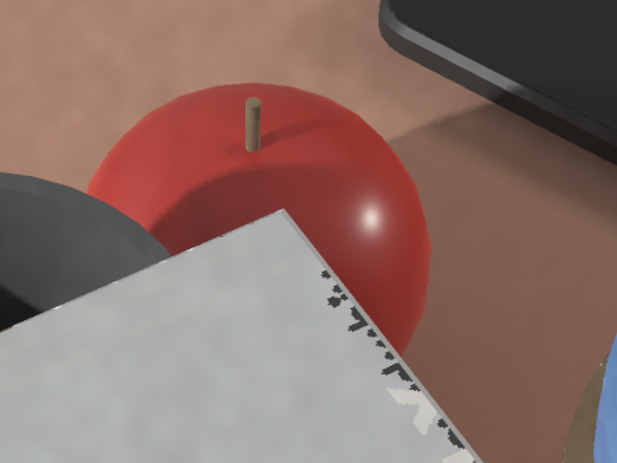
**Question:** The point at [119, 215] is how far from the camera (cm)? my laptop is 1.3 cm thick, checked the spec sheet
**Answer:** 33.6

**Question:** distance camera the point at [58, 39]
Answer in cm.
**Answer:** 48.2

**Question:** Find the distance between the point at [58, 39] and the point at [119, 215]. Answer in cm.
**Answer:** 15.3

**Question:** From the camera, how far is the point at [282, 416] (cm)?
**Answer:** 18.4

